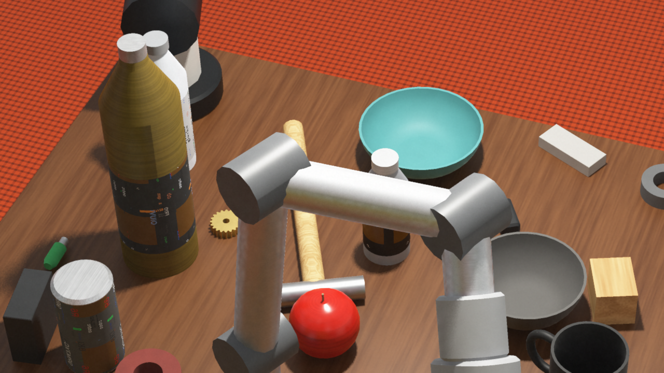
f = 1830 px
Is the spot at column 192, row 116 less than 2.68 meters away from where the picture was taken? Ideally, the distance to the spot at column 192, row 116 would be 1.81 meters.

Yep.

